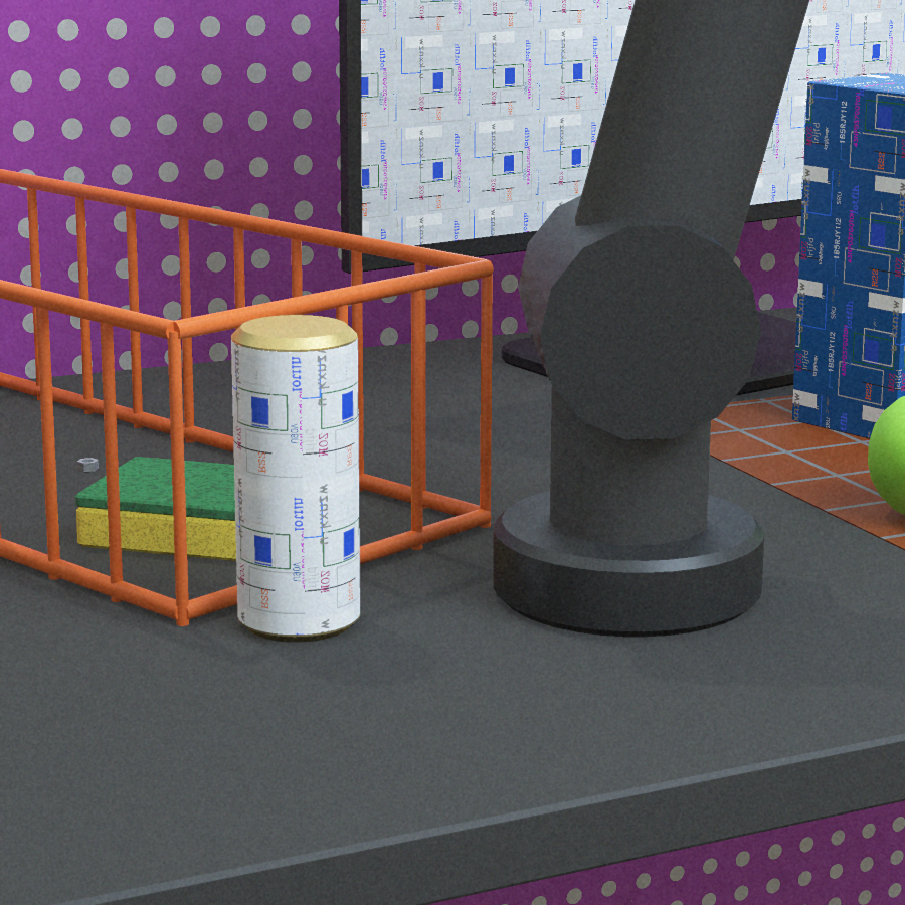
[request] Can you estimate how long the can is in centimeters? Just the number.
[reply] 14
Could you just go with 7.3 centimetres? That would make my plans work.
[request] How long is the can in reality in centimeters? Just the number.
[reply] 14
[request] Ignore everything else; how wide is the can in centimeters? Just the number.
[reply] 5.2
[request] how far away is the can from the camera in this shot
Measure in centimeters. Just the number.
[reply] 94.3
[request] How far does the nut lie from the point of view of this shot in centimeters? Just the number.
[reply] 120.6
